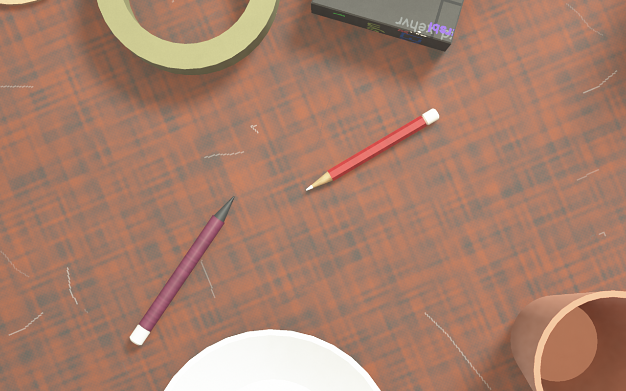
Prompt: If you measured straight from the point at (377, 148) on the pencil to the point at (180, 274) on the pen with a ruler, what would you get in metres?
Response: 0.135 metres

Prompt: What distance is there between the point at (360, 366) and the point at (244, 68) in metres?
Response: 0.184 metres

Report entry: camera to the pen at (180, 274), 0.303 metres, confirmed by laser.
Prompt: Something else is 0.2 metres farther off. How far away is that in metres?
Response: 0.503 metres

